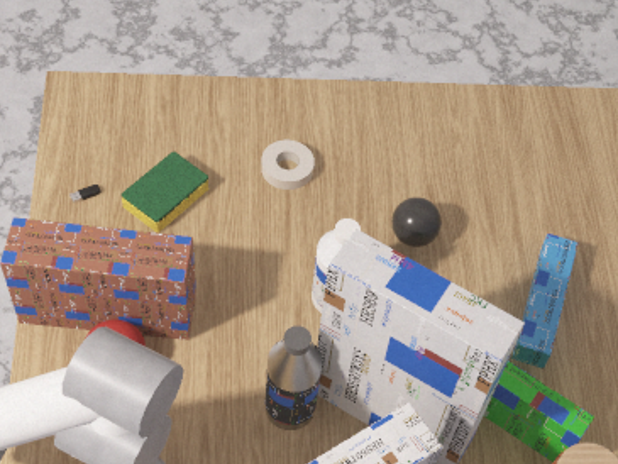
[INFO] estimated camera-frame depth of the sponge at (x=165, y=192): 1.5 metres
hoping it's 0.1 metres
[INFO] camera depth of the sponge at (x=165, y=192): 1.5 metres
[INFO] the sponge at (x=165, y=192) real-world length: 0.1 metres
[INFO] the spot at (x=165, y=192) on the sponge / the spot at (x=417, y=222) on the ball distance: 0.3 metres
